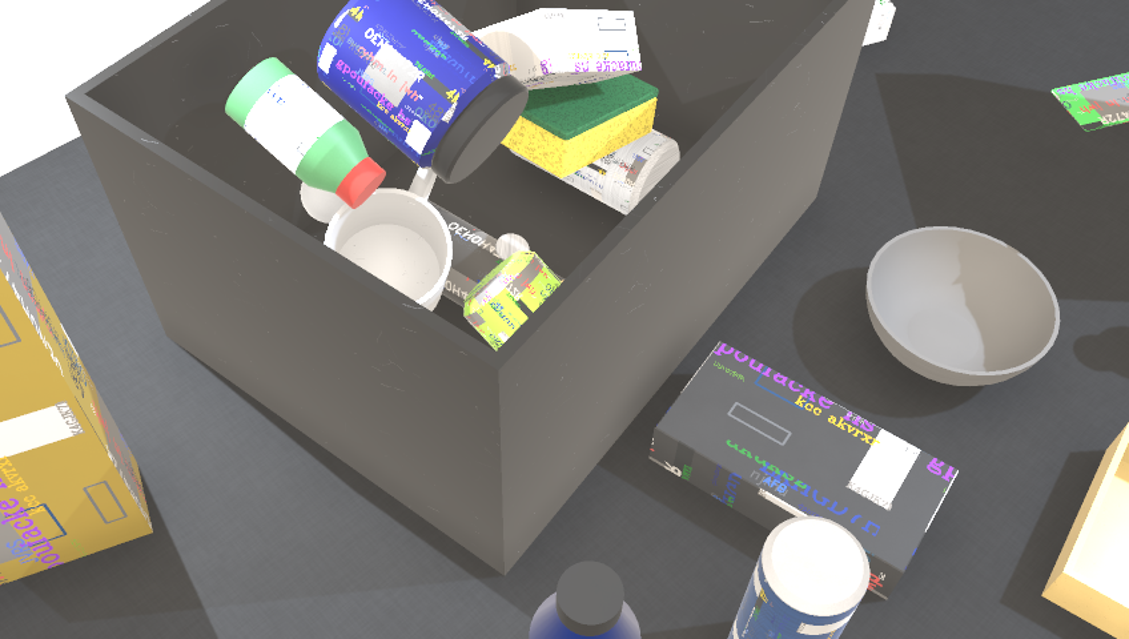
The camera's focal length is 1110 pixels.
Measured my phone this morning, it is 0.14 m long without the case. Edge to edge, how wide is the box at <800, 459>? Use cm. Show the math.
Depth ≈ 70.4 cm
Opposite edges: (763, 526), (835, 405)
Size in the image = √((835 − 763)² + (526 − 405)²) = 141 px
Physical size = depth × size in the image / focal length = 70.4 × 141 / 1110 = 8.9 cm
